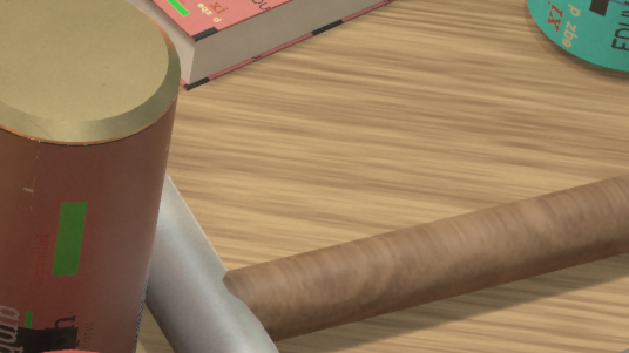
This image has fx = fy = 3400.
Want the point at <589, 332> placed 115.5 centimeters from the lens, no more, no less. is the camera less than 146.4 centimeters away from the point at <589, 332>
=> Yes.
